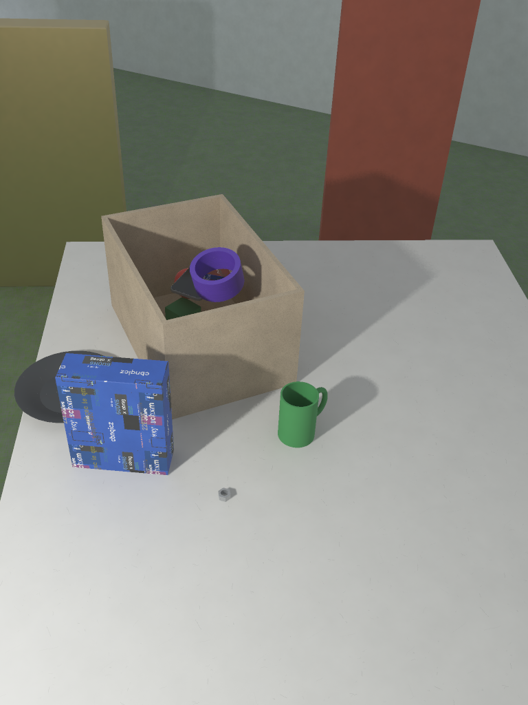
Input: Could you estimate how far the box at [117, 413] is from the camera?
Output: About 116 cm.
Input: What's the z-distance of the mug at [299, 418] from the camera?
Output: About 125.9 cm.
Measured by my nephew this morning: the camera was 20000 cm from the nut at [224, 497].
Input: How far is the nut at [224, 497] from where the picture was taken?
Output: 20000 cm can't be right. It looks like about 120.2 cm.
